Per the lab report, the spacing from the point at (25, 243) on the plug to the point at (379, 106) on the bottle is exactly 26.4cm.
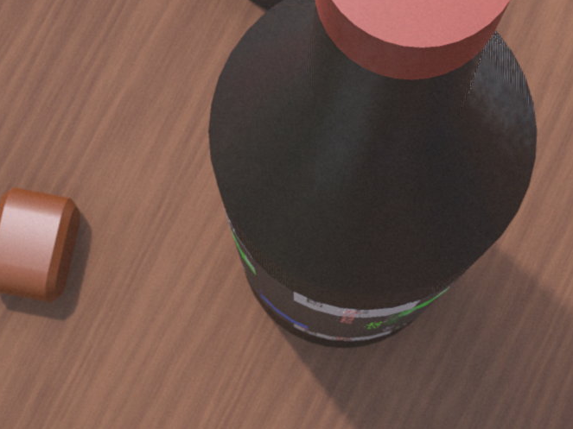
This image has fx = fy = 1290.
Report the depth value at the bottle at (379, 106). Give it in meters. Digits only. 0.218
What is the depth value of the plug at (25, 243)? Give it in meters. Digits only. 0.458
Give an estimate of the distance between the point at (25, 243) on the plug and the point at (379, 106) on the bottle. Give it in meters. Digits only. 0.264
